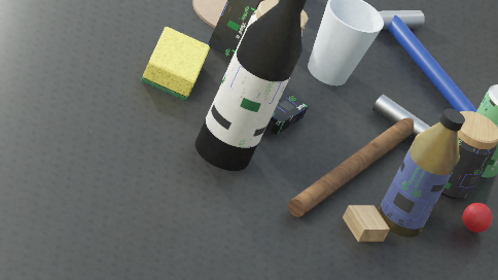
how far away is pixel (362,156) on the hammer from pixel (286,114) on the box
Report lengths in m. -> 0.12
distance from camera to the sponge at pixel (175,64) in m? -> 3.38
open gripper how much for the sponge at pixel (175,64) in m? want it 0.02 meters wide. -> 0.06
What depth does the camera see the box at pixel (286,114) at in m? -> 3.42
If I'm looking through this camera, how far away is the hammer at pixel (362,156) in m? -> 3.42
